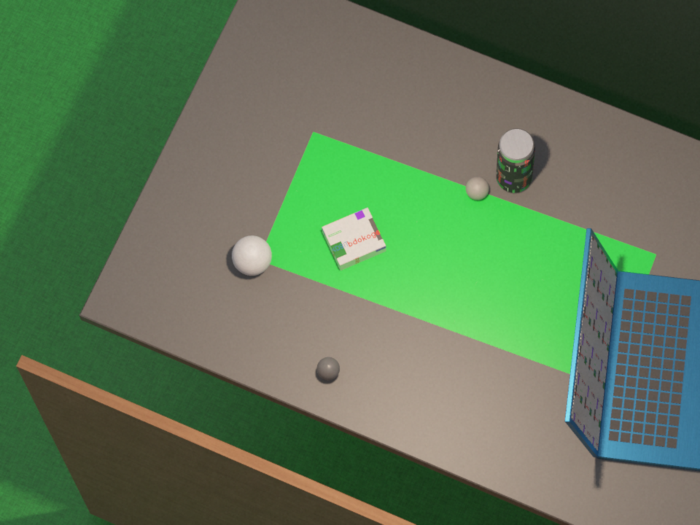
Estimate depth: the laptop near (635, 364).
About 4.46m

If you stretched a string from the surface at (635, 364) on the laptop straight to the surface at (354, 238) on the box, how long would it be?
About 0.51m

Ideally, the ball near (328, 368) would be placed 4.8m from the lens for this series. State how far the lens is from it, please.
About 4.45m

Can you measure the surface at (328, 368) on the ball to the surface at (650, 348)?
About 0.53m

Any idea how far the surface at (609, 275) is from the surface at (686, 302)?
About 0.14m

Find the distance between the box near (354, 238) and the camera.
About 4.53m

